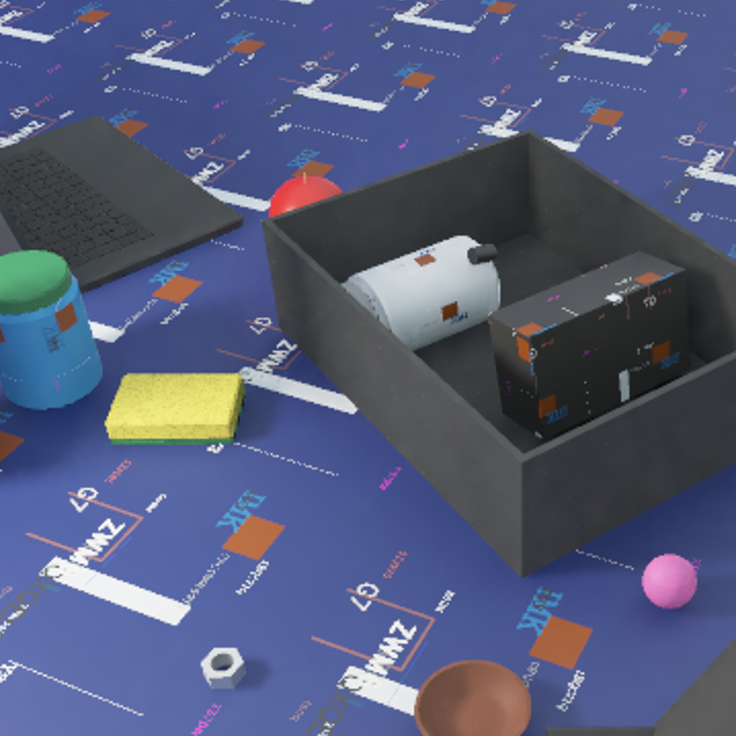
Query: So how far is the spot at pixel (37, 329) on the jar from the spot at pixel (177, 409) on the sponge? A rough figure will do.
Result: 13 cm.
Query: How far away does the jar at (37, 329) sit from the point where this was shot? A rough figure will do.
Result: 101 cm.
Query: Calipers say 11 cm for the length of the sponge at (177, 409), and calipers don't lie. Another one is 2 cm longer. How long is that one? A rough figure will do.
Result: 13 cm.
